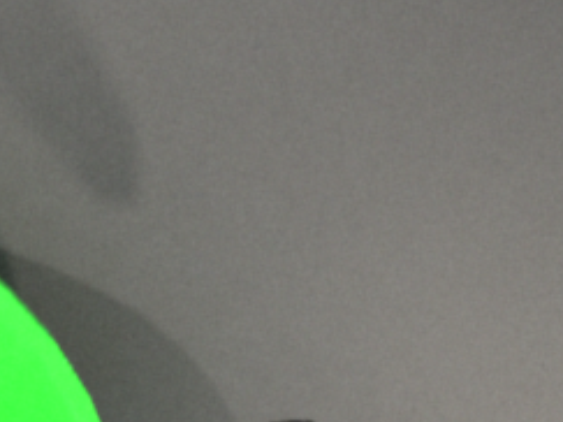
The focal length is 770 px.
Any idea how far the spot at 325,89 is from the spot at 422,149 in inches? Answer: Looks like 0.9 in.
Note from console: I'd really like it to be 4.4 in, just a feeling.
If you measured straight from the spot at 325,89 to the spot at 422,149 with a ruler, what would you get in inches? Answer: 0.9 in
